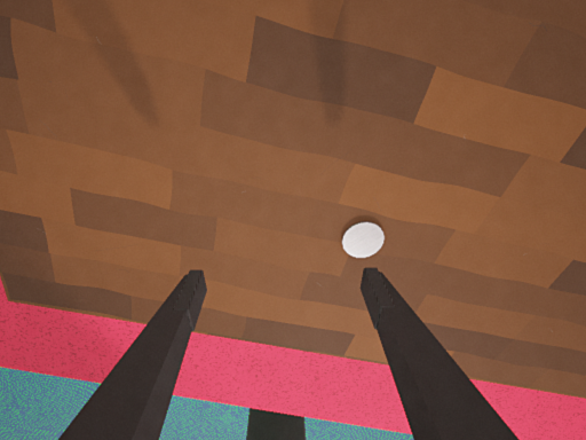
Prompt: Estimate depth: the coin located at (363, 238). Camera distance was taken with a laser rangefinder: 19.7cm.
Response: 19.7cm

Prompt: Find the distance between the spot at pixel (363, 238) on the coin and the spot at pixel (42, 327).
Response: roughly 29.9cm

